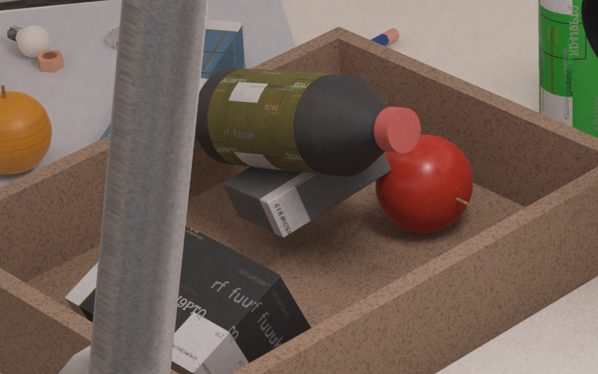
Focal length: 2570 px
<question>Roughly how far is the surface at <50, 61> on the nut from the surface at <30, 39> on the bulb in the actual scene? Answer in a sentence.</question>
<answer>Measured in 3D, the distance from the surface at <50, 61> on the nut to the surface at <30, 39> on the bulb is 0.03 m.</answer>
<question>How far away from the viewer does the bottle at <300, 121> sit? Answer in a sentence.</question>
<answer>In camera coordinates, the bottle at <300, 121> has a depth of 1.71 m.</answer>
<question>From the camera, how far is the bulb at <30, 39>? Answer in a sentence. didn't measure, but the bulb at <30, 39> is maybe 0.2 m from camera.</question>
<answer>Measured from the camera, the bulb at <30, 39> is 2.08 m away.</answer>
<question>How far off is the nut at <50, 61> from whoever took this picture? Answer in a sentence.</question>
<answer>The camera is separated from the nut at <50, 61> by 2.06 m.</answer>
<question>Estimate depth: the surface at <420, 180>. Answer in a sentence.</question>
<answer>The camera is separated from the surface at <420, 180> by 1.78 m.</answer>
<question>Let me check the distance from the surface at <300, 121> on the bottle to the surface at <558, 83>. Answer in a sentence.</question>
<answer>Between the surface at <300, 121> on the bottle and the surface at <558, 83>, the distance is 0.26 m.</answer>
